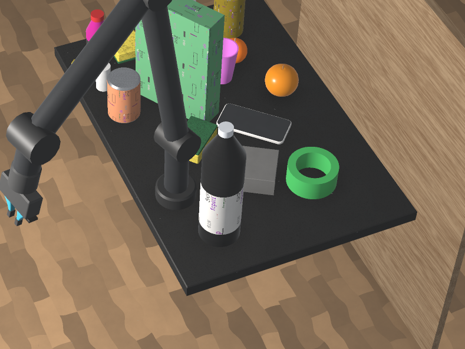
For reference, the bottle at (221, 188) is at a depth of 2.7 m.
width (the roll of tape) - 0.11 m
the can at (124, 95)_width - 0.07 m
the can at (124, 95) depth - 3 m
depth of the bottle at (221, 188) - 2.7 m
